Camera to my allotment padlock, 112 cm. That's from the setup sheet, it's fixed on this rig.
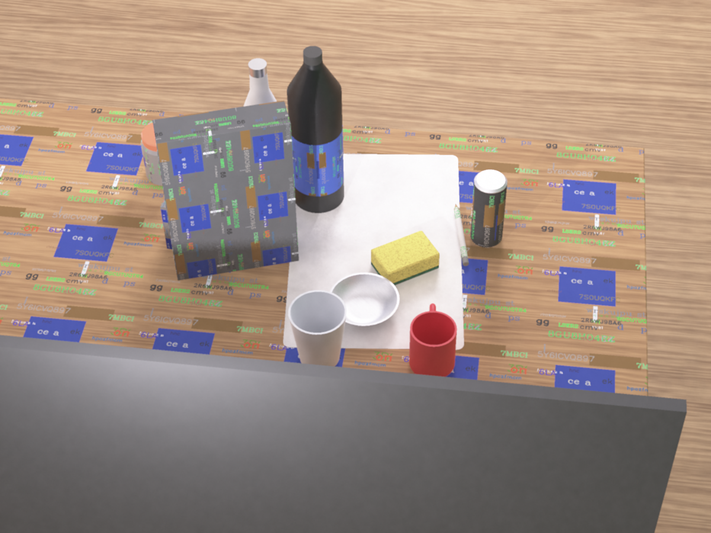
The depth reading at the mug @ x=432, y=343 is 217 cm.
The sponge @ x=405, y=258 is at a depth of 225 cm.
